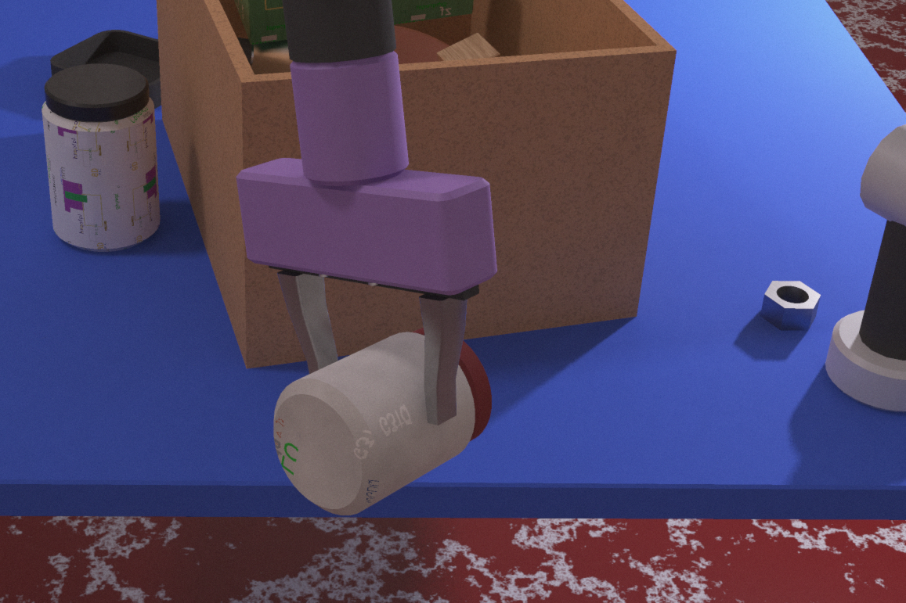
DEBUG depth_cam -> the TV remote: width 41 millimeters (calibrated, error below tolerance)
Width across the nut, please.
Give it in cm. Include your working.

Distance from the camera ≈ 112.3 cm
Opposite edges: (764, 300), (817, 311)
Apparent span = √((817 - 764)² + (311 - 300)²) = 54 px
Focal length ≈ 1480 px
True span = distance from the camera · apparent span / focal length = 112.3 · 54 / 1480 = 4.1 cm
